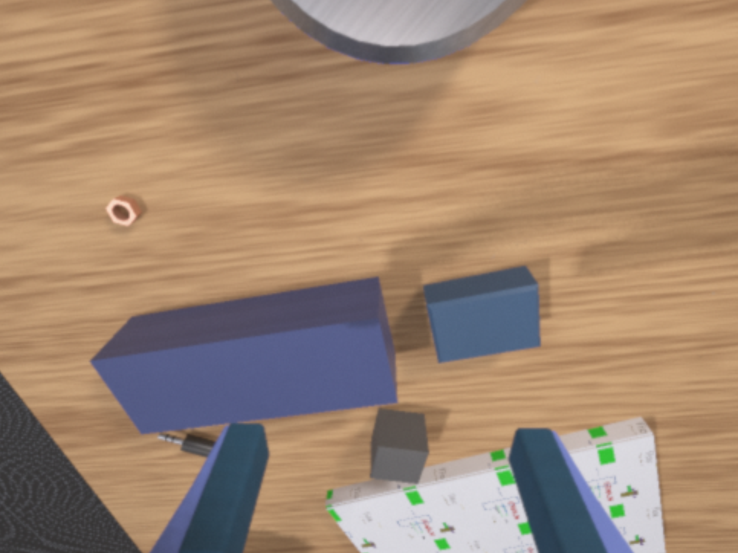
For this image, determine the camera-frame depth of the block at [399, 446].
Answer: approx. 189mm
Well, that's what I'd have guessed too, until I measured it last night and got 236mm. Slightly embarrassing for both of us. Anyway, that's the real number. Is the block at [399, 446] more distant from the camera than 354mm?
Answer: no
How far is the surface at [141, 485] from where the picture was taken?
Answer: approx. 309mm
